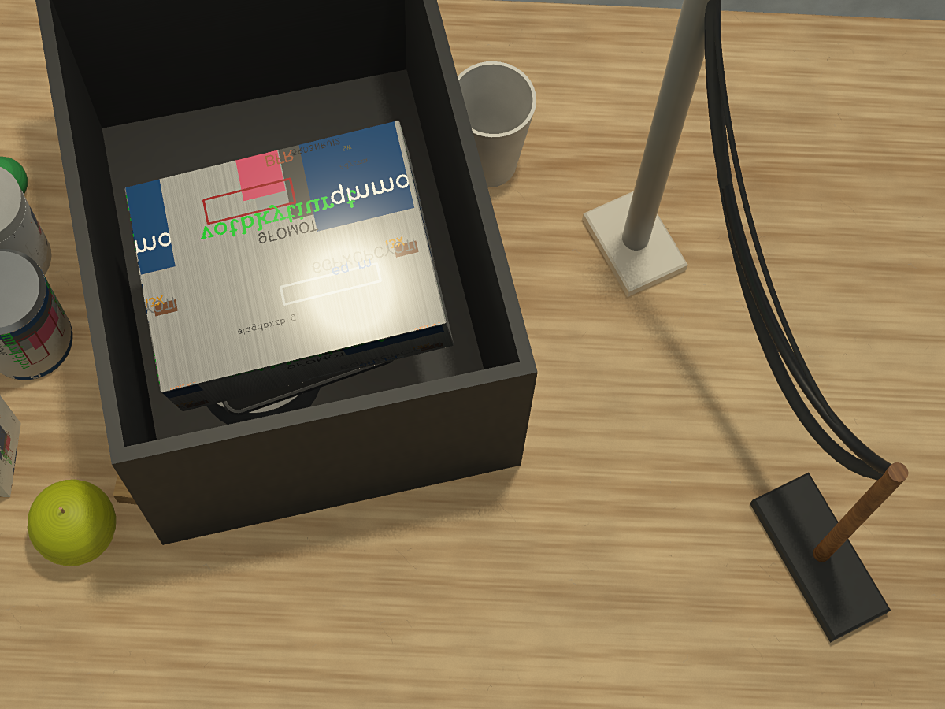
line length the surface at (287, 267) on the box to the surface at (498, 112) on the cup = 30.5 centimetres
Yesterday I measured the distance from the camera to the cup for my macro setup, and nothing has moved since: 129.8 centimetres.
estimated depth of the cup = 129.8 centimetres
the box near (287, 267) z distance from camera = 109.7 centimetres
